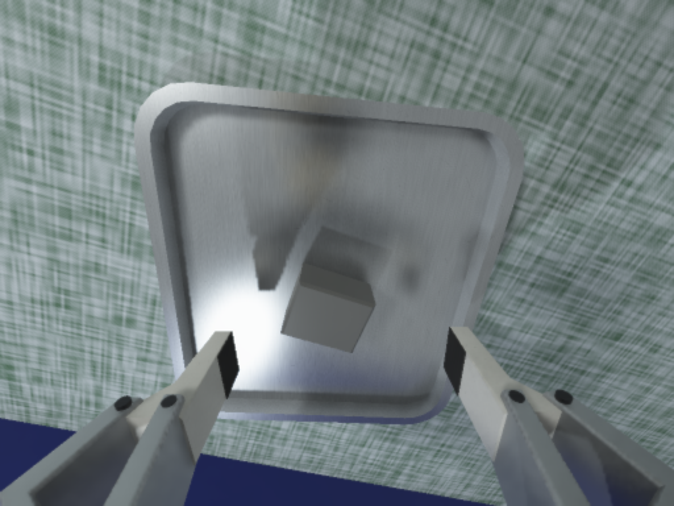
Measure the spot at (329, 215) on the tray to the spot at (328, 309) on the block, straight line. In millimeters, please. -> 47 mm
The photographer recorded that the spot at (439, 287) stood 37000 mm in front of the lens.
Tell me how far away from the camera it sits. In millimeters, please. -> Roughly 160 mm. The 37000 mm figure must have the wrong number or unit.
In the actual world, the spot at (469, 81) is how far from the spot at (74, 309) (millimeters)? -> 242 mm
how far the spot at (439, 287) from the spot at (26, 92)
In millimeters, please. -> 217 mm
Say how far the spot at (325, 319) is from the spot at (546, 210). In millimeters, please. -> 130 mm
